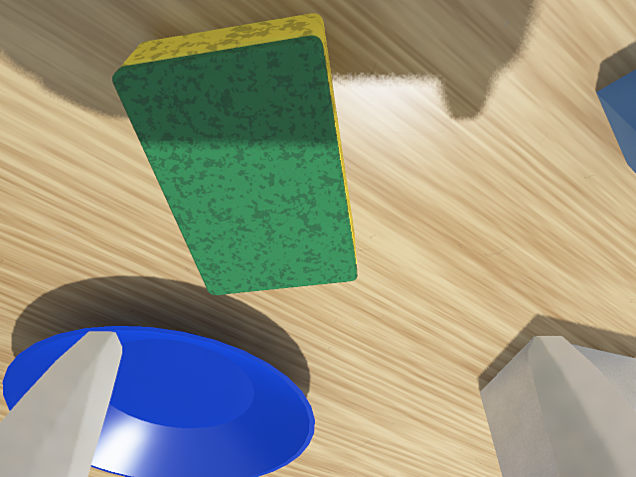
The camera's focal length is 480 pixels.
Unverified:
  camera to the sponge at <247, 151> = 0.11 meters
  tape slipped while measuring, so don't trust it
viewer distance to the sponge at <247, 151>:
0.15 meters
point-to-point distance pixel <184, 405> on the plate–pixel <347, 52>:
0.23 meters
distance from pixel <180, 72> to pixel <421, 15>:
0.07 meters
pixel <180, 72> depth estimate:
0.13 meters
